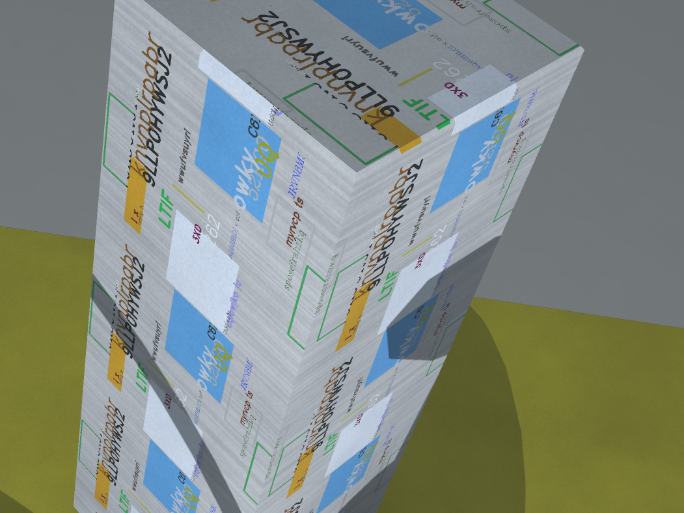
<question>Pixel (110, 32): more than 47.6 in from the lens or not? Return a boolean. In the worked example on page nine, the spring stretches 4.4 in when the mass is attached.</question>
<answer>True.</answer>
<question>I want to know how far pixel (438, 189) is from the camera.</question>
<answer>~9.2 in.</answer>
